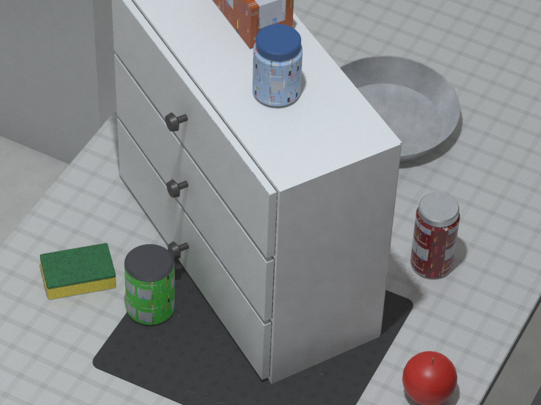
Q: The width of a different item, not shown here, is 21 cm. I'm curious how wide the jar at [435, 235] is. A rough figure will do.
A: roughly 7 cm
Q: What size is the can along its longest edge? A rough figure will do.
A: It's about 13 cm long.
